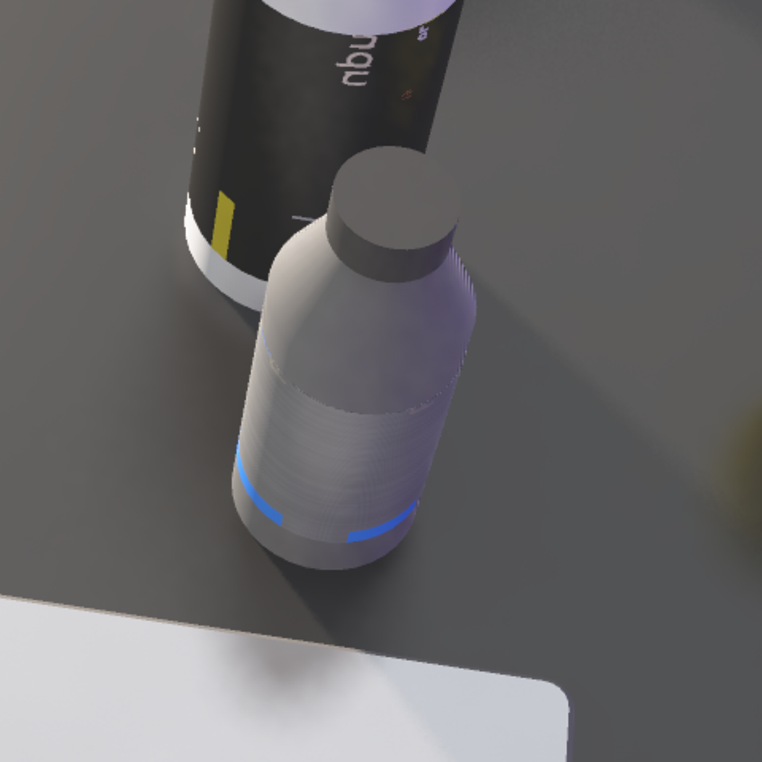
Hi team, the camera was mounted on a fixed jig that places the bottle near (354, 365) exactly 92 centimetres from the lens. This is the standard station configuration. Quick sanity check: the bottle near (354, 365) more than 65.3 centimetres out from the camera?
Yes
